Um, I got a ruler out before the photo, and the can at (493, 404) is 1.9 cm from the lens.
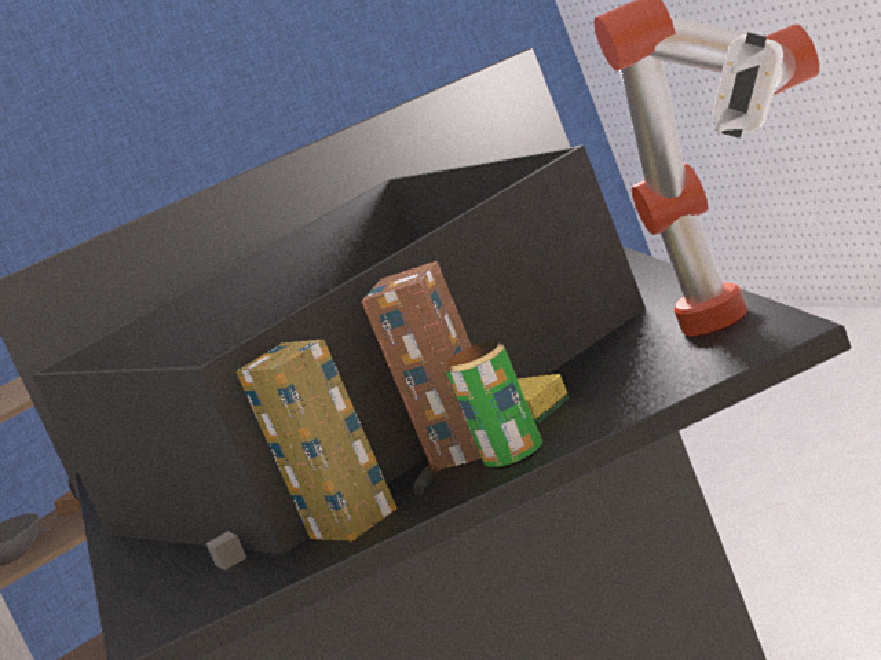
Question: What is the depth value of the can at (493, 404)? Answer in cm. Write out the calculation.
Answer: 1.9 cm can't be right, so I'll go by the picture.
Physical span ≈ 13.2 cm
Endpoints: (469, 347), (518, 463)
Span in pixels = sqrt((518 - 469)^2 + (463 - 347)^2) = 126 px
Focal length ≈ 1820 px
Depth = focal length * physical span / span in pixels = 1820 * 13.2 / 126 = 190.7 cm
